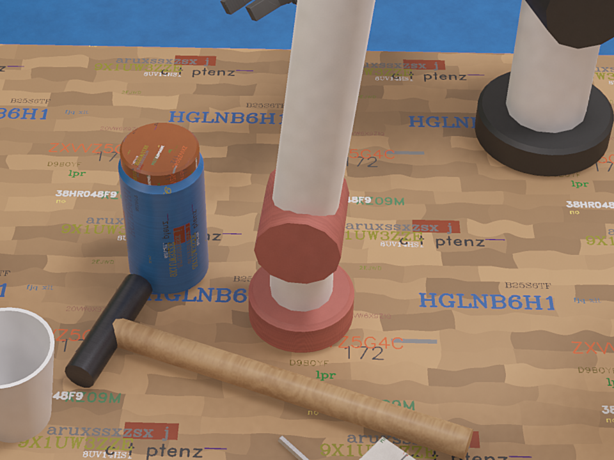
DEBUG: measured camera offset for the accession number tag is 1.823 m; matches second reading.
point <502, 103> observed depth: 1.324 m
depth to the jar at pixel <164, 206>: 1.104 m
